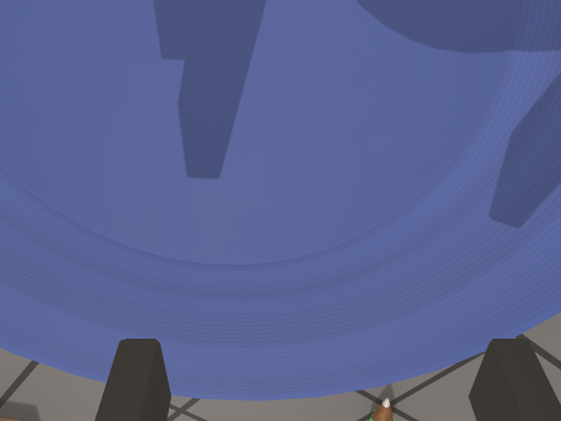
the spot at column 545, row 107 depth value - 4.5 in
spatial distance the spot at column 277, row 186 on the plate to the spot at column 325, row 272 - 1.3 in
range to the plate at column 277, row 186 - 5.3 in
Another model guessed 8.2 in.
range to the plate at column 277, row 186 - 5.3 in
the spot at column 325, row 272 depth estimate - 5.9 in
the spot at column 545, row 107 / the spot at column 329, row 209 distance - 2.3 in
